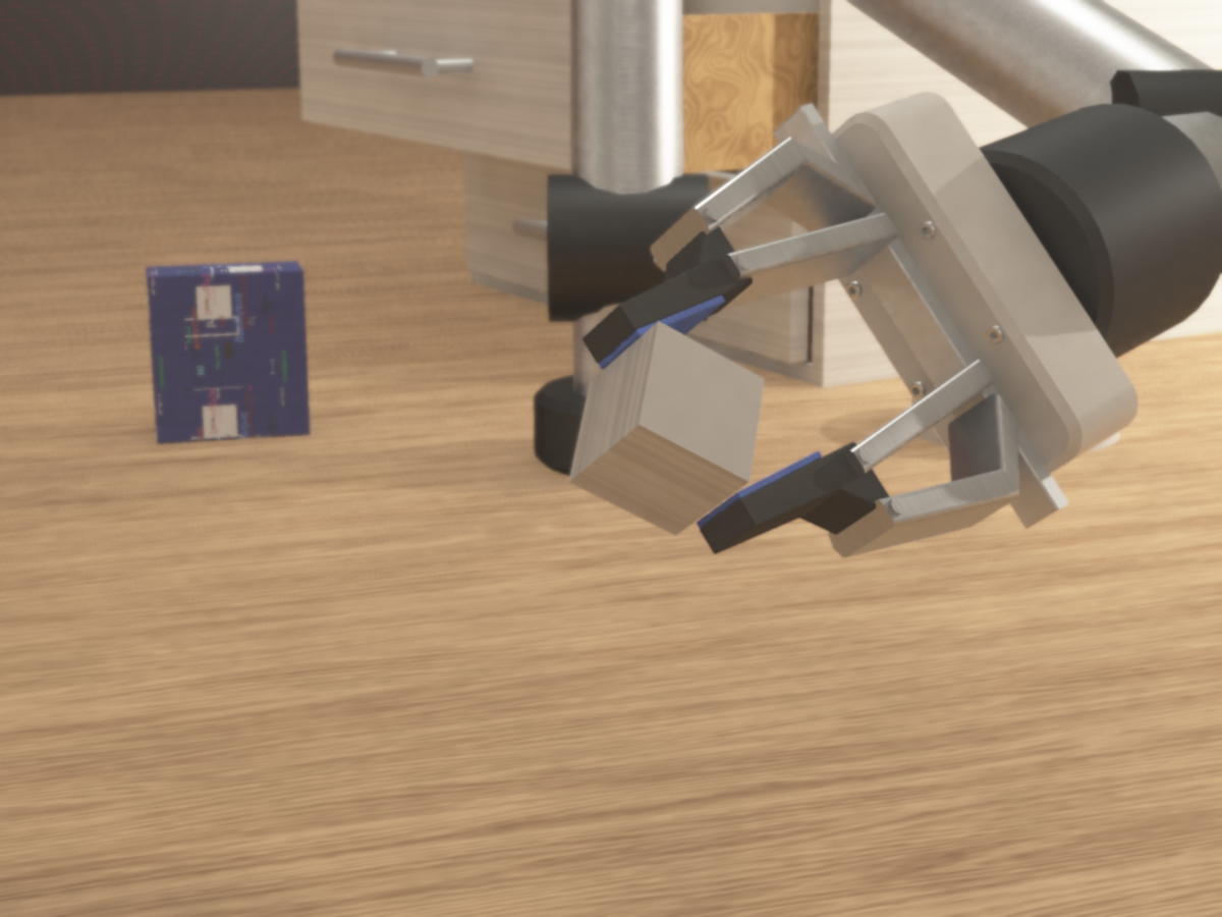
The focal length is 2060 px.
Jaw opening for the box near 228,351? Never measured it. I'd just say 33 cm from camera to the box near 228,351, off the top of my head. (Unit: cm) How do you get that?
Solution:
Depth ≈ 101.3 cm
Edge pixels: (150, 355), (306, 346)
Size in the image = √((306 − 150)² + (355 − 346)²) = 156 px
True size = depth × size in the image ÷ focal length = 101.3 × 156 ÷ 2060 = 7.7 cm
